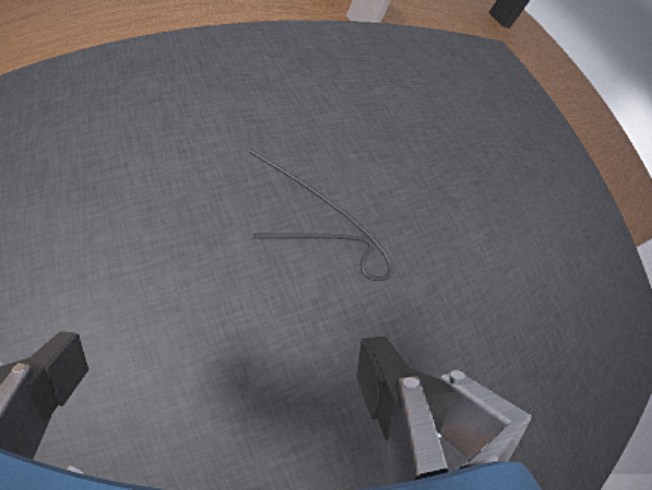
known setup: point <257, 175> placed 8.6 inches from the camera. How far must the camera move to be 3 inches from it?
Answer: It works out to 5.6 inches.
